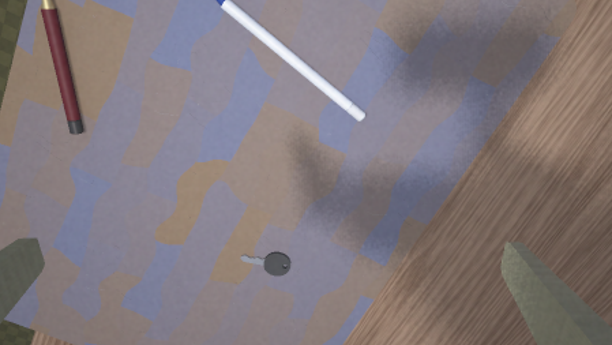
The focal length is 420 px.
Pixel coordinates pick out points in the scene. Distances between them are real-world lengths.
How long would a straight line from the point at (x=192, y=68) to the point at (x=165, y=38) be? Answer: 2.7 cm
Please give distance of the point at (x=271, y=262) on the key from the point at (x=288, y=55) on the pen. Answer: 18.1 cm
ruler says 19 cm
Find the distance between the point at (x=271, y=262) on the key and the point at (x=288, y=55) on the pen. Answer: 19 cm
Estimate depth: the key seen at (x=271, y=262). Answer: 39.4 cm
